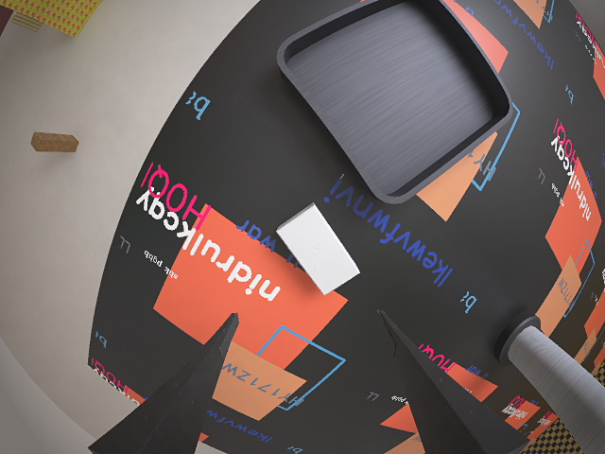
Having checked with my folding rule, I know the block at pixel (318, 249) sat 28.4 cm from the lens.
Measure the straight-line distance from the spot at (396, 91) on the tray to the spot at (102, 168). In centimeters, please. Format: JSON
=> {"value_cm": 197.3}
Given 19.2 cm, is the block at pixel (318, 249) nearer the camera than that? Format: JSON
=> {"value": false}
